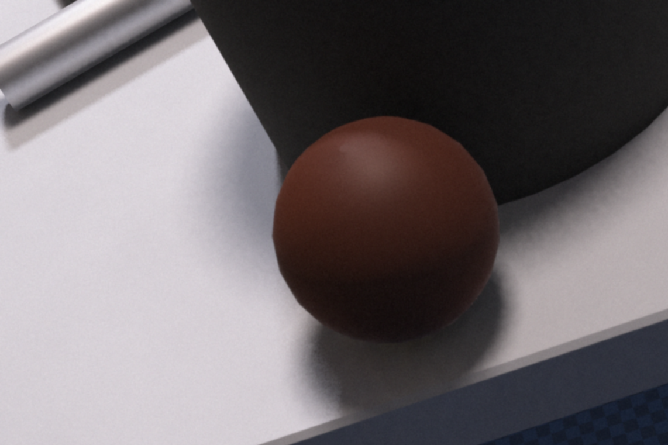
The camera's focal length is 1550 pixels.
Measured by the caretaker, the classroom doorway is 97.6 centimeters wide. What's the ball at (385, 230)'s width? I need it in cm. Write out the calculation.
Distance ~ 44.5 cm
Edges: (276, 254), (496, 205)
Apparent size = sqrt((496 - 276)**2 + (254 - 205)**2) = 225 px
Actual size = distance * apparent size / focal length = 44.5 * 225 / 1550 = 6.5 cm
